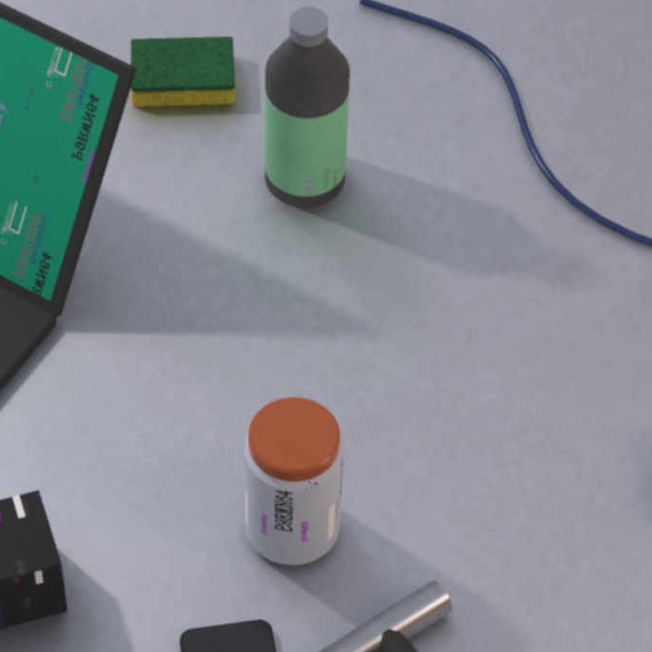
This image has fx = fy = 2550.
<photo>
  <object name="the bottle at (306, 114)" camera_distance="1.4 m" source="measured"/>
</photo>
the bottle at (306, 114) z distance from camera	1.4 m
